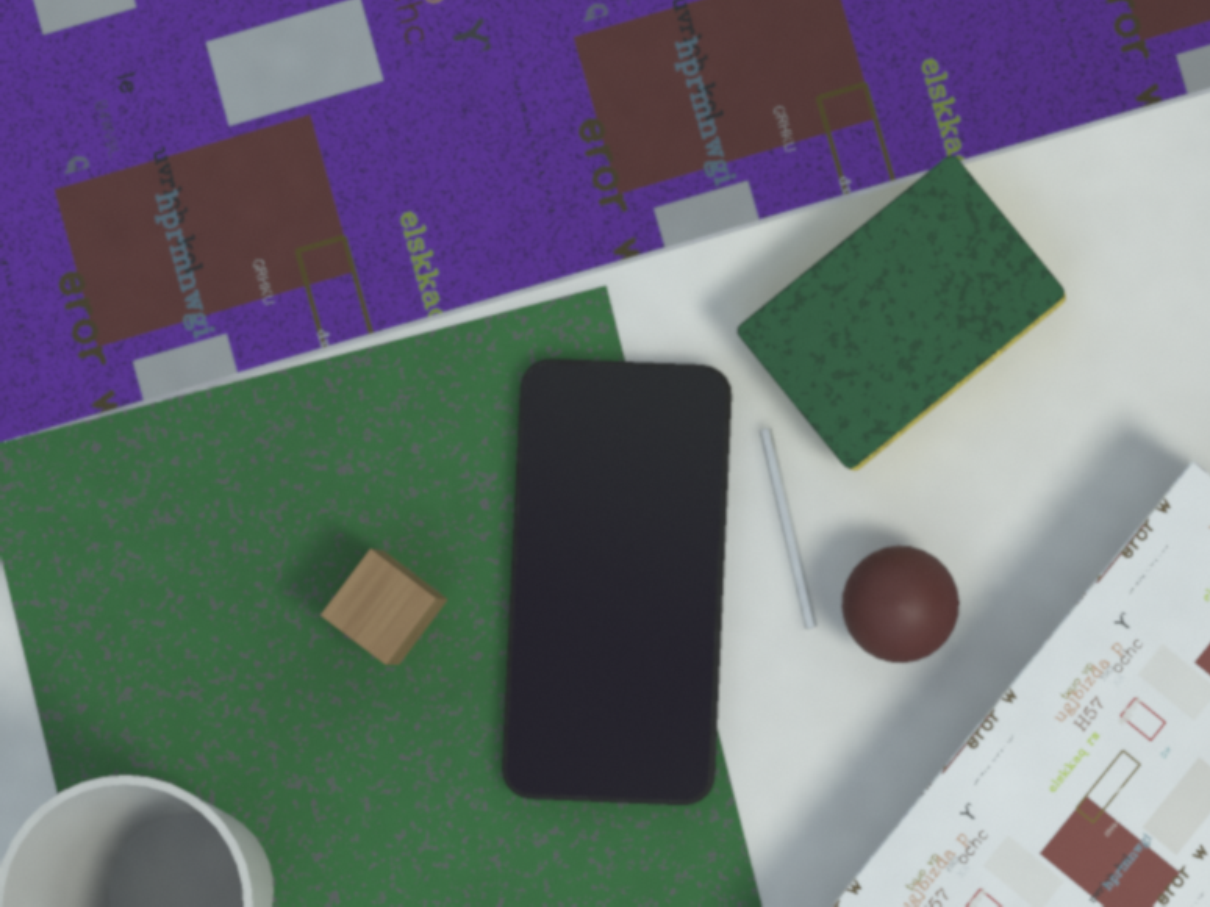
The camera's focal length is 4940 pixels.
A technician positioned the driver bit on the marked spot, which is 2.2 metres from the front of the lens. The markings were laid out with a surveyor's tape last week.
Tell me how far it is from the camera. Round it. The answer is 2.2 metres.
